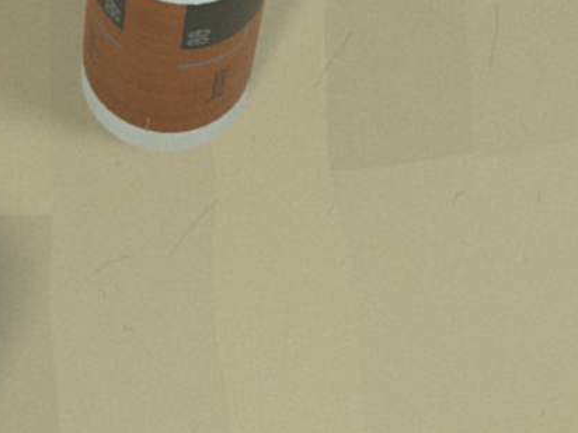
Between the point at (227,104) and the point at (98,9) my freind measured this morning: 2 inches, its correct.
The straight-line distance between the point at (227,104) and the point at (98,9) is 2 inches.
